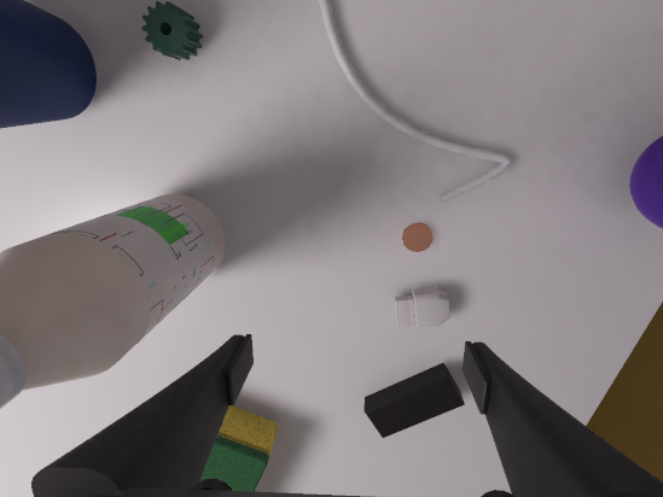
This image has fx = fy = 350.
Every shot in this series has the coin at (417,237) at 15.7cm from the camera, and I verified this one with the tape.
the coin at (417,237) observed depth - 15.7cm
